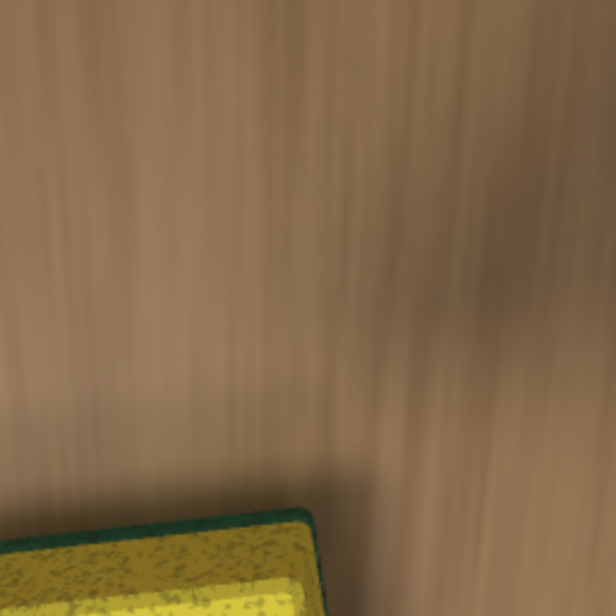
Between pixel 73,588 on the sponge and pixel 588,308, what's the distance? 11.6 centimeters
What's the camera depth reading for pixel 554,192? 18 centimeters
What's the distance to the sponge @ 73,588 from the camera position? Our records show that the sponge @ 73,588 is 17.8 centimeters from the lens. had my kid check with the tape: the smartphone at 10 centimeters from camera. 17.8 centimeters
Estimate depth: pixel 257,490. 19.9 centimeters
